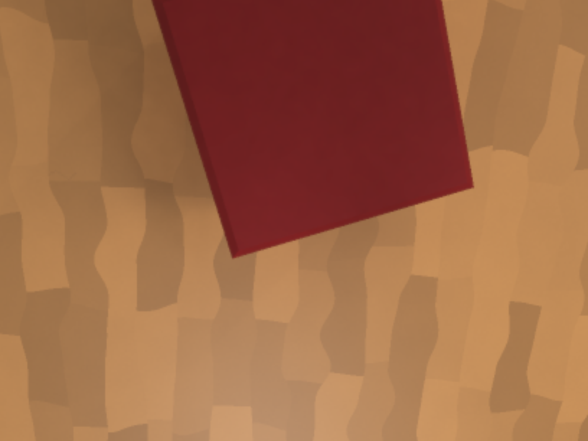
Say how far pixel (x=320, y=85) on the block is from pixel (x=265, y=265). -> Roughly 54 millimeters.
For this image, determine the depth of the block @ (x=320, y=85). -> Roughly 83 millimeters.
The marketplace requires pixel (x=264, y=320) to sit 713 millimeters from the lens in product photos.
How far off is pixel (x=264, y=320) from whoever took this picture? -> Roughly 131 millimeters.
